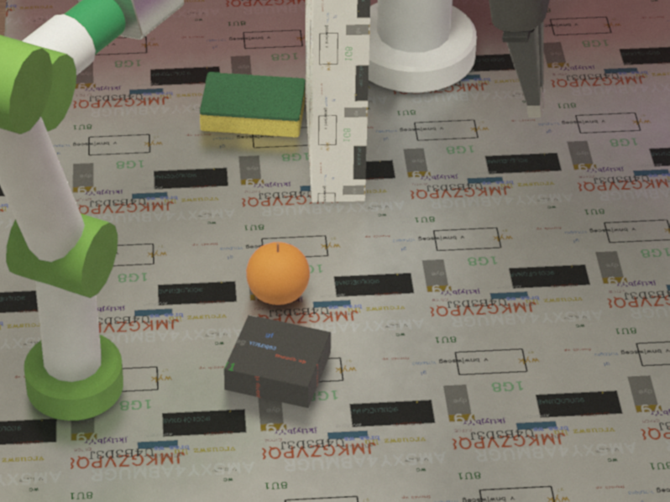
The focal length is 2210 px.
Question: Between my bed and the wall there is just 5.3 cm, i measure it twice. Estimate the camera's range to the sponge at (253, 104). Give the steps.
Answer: Actual size ~ 10.7 cm
Edges: (202, 101), (303, 107)
Apparent size = sqrt((303 - 202)**2 + (107 - 101)**2) = 101 px
Distance from the camera = focal length * actual size / apparent size = 2210 * 10.7 / 101 = 234.1 cm
